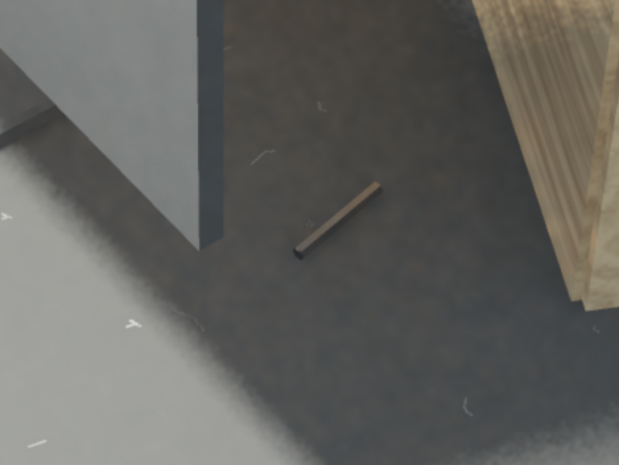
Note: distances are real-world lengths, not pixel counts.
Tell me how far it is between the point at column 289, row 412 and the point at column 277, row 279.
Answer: 54 millimeters
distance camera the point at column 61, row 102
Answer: 773 millimeters
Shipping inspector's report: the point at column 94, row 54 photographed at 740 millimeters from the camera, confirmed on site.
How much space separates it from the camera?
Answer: 740 millimeters
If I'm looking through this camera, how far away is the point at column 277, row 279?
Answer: 909 millimeters
